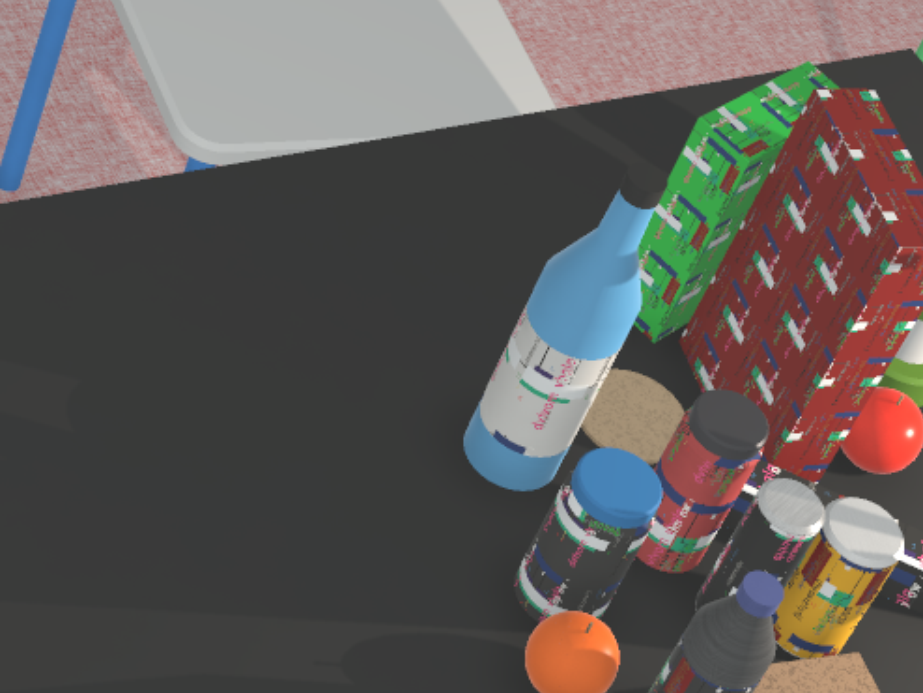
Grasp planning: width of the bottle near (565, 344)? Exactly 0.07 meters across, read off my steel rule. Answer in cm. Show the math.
Actual size = 7.0 cm (given)
Answer: 7.0 cm
